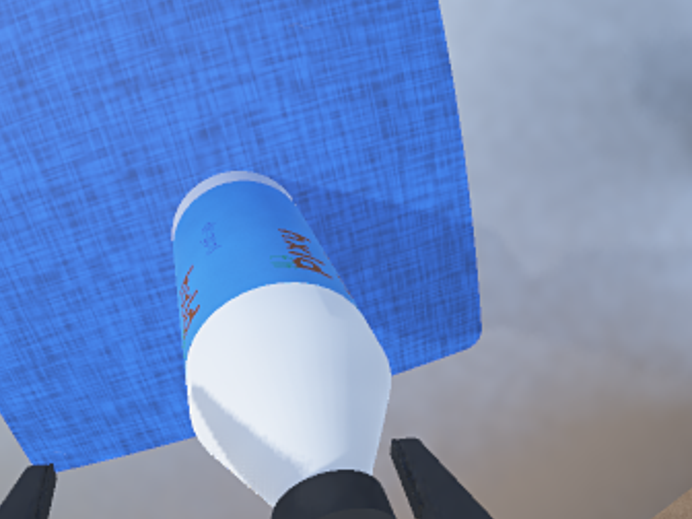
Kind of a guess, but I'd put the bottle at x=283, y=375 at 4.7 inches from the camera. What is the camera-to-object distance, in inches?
6.5 inches
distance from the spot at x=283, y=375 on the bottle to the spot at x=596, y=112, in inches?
10.4 inches
